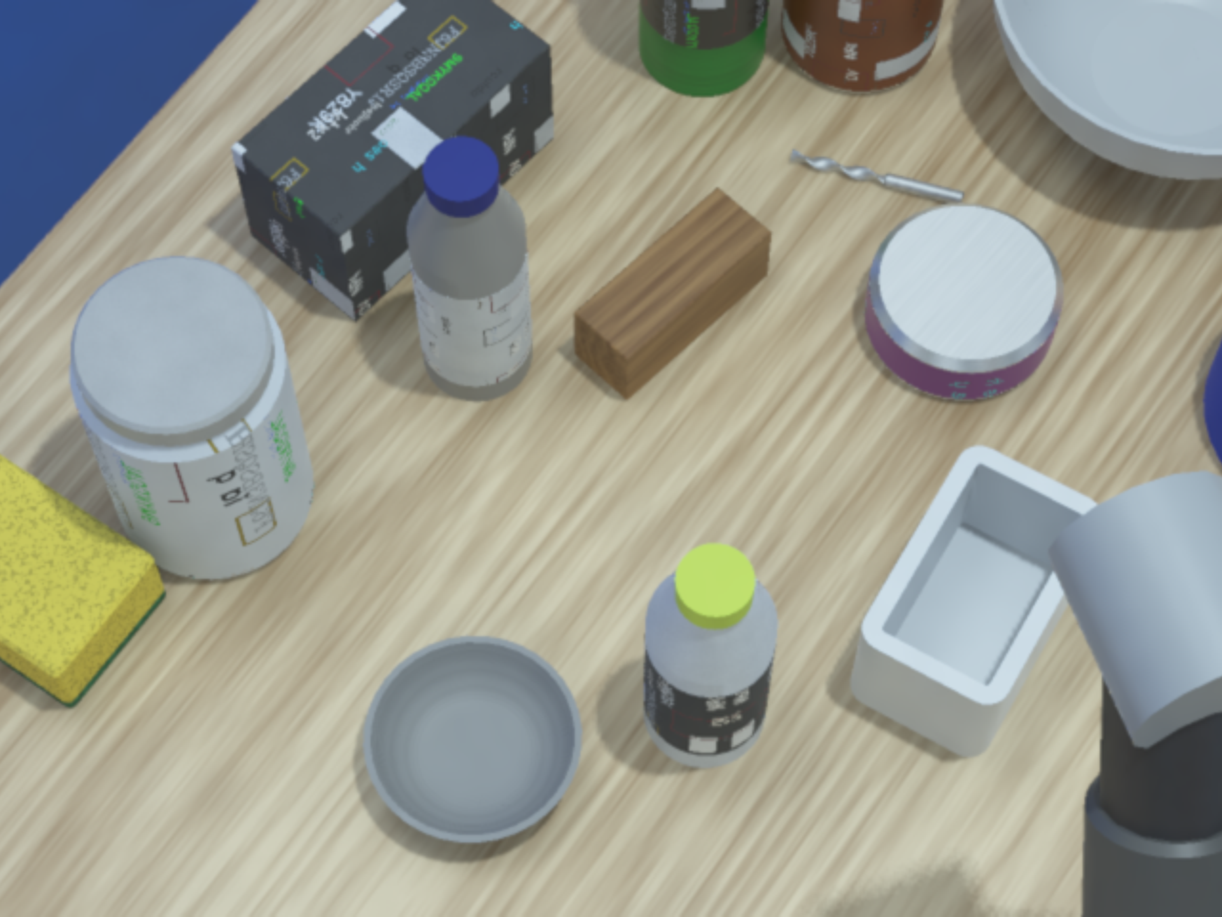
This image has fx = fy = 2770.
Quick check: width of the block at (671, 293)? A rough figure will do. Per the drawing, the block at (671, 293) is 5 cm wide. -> 5 cm.
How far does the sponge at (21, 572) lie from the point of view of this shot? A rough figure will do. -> 125 cm.
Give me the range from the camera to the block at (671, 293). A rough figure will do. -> 130 cm.
